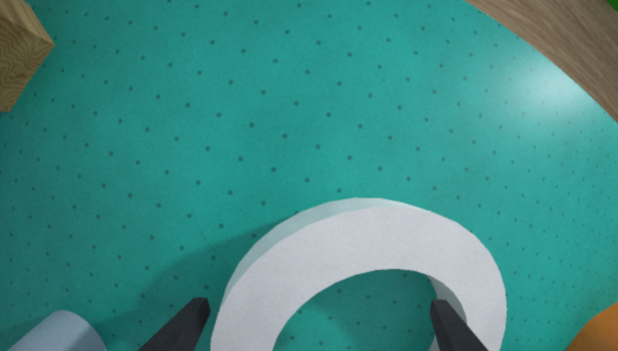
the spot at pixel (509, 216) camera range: 4.9 inches
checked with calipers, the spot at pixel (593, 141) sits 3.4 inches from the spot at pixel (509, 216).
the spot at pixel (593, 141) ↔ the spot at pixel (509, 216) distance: 3.4 inches
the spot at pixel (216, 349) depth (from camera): 3.5 inches
